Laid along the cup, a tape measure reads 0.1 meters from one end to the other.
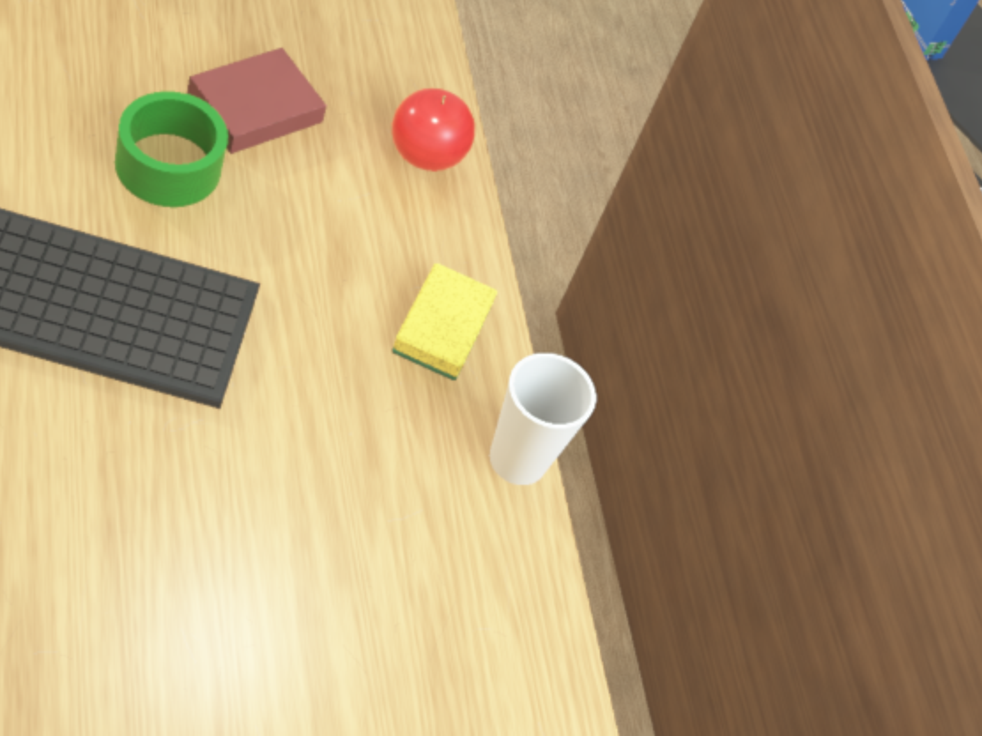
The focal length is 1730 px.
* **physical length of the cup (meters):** 0.1
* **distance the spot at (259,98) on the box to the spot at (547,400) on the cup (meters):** 0.4
